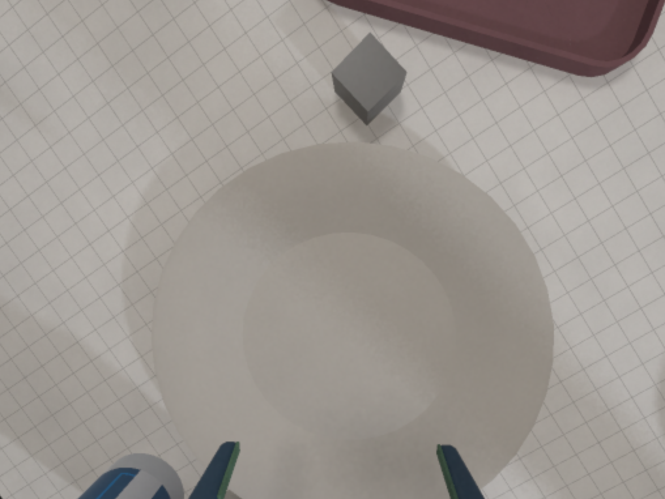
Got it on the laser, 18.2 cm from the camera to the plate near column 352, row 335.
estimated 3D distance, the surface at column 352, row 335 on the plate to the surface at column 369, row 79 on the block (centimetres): 11.8
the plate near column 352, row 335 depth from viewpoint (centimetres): 18.2
